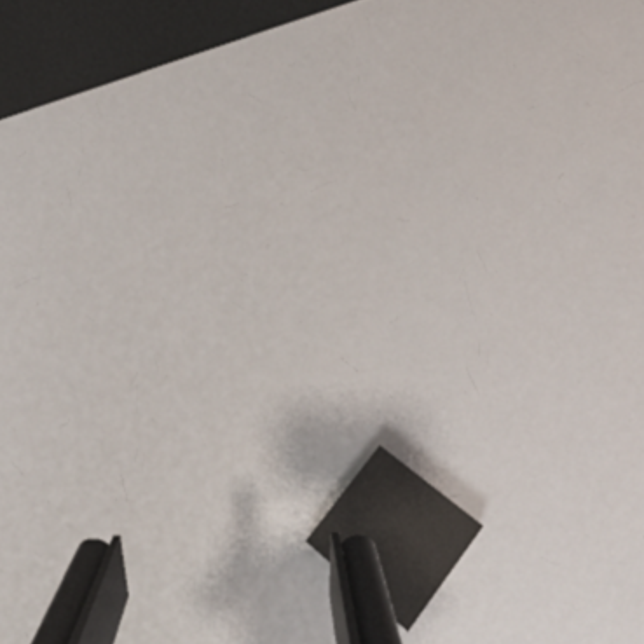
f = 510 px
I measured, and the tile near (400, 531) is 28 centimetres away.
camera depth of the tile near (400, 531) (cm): 28
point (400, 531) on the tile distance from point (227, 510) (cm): 9.8
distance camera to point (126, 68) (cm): 124.9
